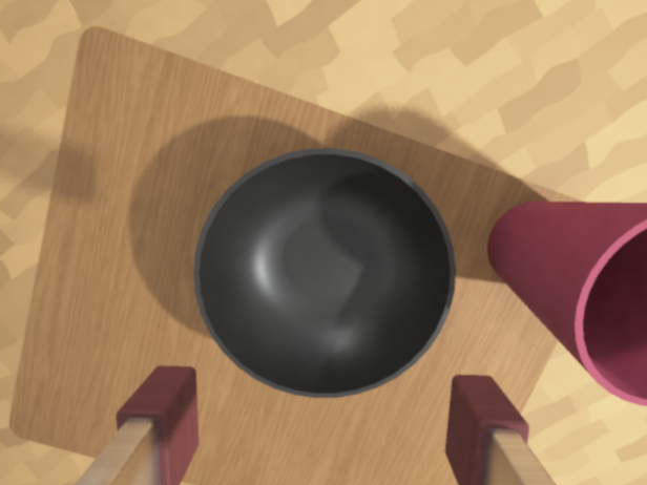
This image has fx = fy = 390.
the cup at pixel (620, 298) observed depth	21 cm.
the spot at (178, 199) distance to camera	24.9 cm.
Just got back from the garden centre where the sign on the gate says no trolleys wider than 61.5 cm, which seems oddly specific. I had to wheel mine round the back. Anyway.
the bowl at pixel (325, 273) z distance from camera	25.5 cm.
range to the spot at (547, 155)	24.3 cm.
